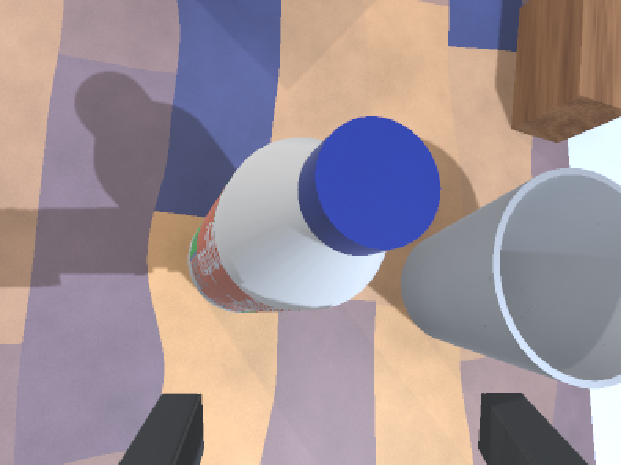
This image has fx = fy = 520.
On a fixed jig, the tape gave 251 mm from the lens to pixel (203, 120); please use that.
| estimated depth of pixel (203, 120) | 251 mm |
